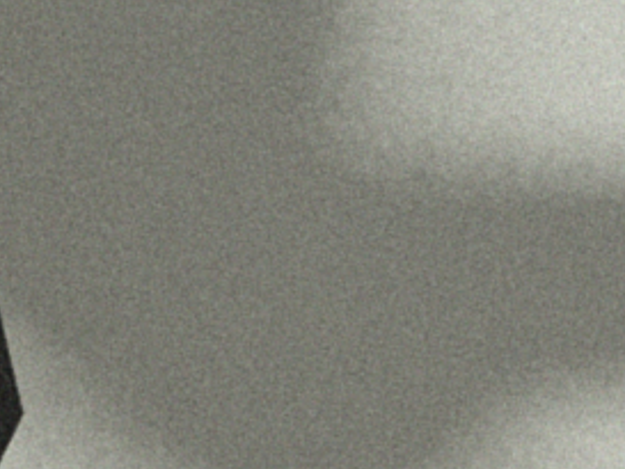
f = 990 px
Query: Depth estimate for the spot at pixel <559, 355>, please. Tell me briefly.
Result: Seen from the camera, the spot at pixel <559, 355> lies at a depth of 15.6 cm.
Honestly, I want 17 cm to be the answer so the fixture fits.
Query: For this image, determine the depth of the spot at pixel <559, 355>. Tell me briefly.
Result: The camera is separated from the spot at pixel <559, 355> by 15.6 cm.
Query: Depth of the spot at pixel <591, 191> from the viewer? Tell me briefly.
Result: The spot at pixel <591, 191> has a depth from the camera of 13.7 cm.
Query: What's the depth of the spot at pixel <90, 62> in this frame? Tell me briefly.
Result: The spot at pixel <90, 62> has a depth from the camera of 13.5 cm.
